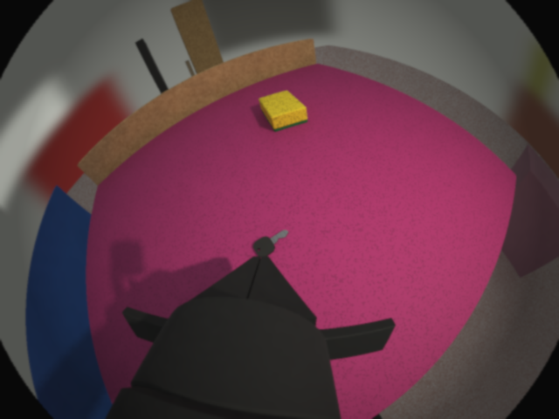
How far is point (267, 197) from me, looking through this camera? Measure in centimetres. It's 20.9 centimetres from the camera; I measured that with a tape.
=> 20.9
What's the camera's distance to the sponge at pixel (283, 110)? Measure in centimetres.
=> 25.7
